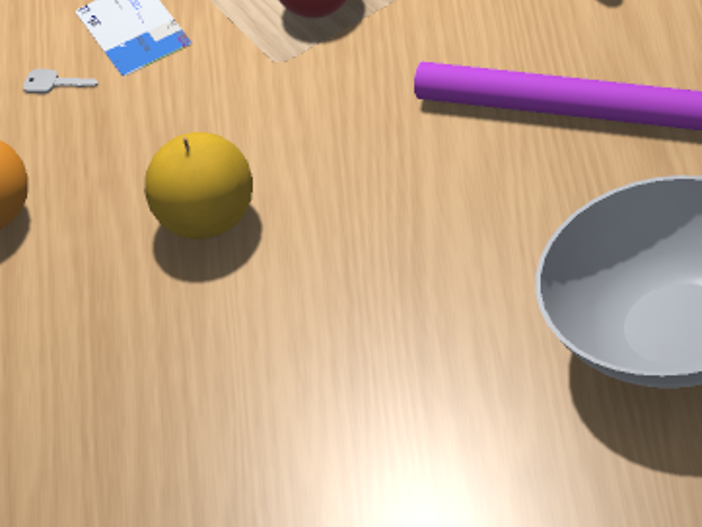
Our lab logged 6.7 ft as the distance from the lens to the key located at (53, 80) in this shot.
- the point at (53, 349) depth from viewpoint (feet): 6.1
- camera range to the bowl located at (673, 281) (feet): 5.9
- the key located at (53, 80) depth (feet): 6.7
